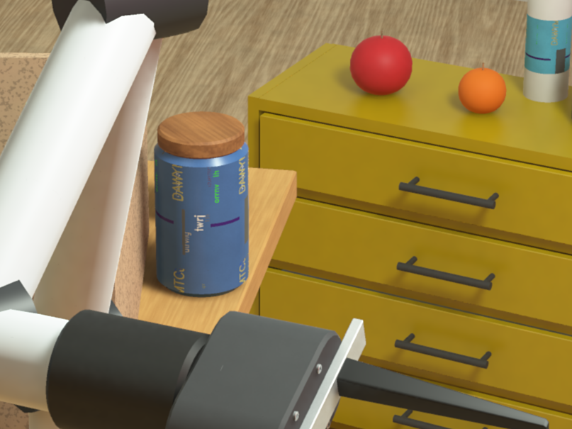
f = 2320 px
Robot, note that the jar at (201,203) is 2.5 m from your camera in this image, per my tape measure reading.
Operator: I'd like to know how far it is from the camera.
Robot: 2.5 m
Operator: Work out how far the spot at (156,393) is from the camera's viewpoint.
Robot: About 1.58 m
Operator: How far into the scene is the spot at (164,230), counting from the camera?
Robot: About 2.53 m
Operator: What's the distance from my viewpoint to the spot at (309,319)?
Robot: About 4.17 m
